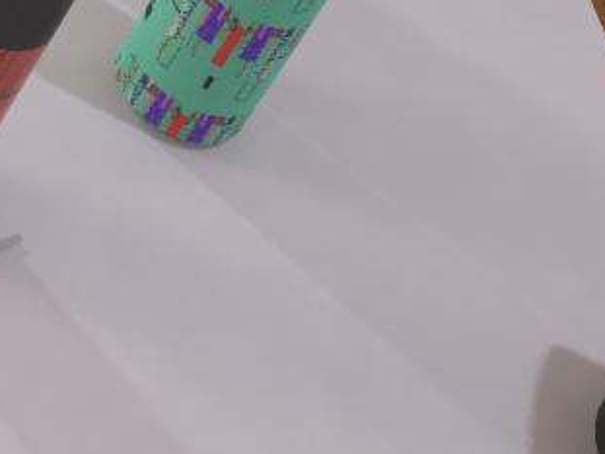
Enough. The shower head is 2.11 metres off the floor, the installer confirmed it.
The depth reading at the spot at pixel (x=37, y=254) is 1.58 metres.
